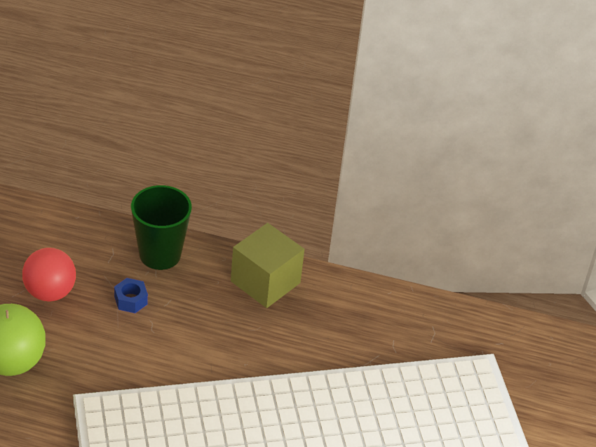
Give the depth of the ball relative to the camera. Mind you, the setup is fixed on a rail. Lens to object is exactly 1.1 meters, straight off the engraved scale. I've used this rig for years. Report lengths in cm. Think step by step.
Depth = 110.0 cm (given)
Answer: 110.0 cm
